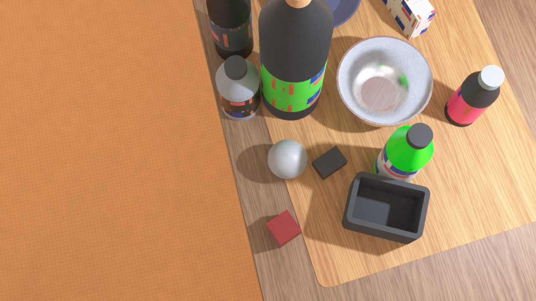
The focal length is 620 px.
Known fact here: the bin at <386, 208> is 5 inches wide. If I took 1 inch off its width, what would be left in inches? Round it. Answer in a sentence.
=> It works out to 4 inches.
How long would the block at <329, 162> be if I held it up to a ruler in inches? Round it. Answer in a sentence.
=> The span of the block at <329, 162> along its longest direction is 2 inches.
